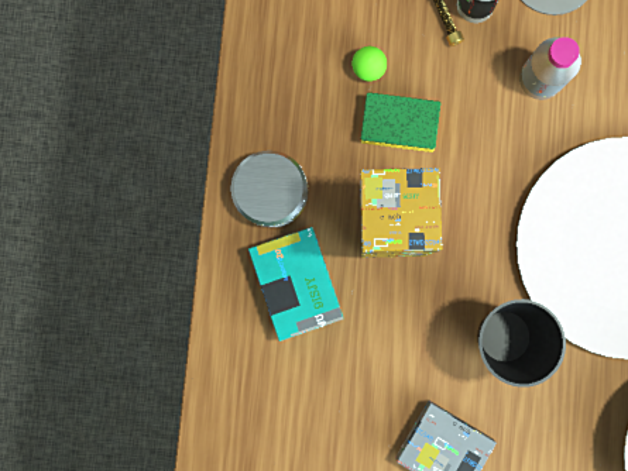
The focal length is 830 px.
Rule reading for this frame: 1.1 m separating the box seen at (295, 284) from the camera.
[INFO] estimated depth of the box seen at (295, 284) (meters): 1.1
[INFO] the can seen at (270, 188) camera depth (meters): 1.11
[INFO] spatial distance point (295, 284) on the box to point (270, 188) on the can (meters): 0.13
